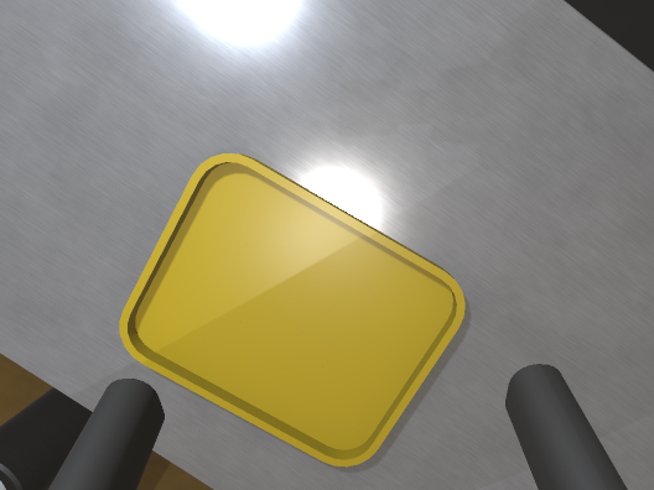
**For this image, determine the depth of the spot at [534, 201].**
Approximately 39.6 cm.

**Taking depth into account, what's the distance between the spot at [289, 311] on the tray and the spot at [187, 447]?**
Approximately 18 cm.

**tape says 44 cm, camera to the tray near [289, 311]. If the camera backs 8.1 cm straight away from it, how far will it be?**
52.1 cm.

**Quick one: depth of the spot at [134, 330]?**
Approximately 44.9 cm.

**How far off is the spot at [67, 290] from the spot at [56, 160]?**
Approximately 12.6 cm.

